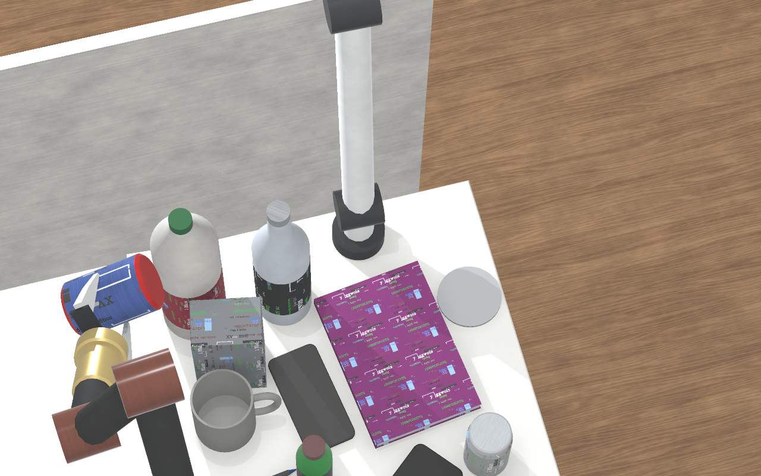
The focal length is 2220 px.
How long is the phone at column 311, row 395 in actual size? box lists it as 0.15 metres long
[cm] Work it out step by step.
True size = 15.0 cm (as stated)
No estimate is needed, so the answer is 15.0 cm.
